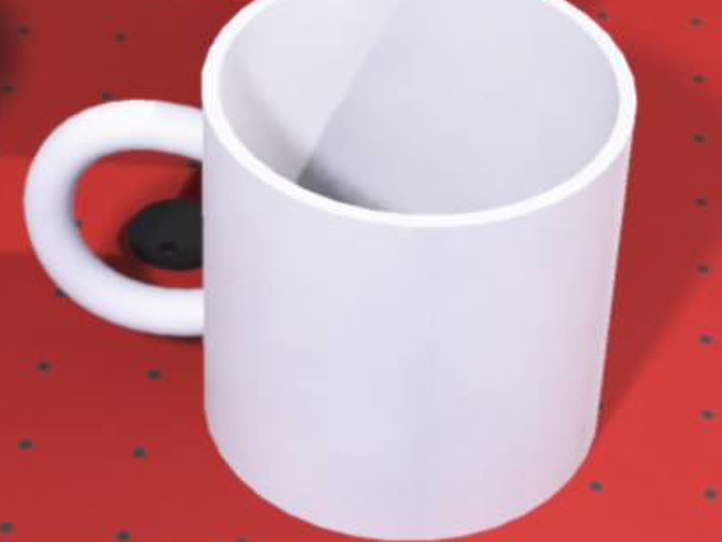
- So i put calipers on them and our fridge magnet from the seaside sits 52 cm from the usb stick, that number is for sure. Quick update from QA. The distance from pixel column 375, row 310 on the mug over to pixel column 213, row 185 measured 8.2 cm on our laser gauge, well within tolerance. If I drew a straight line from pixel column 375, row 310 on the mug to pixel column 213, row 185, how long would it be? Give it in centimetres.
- 8.2 cm.
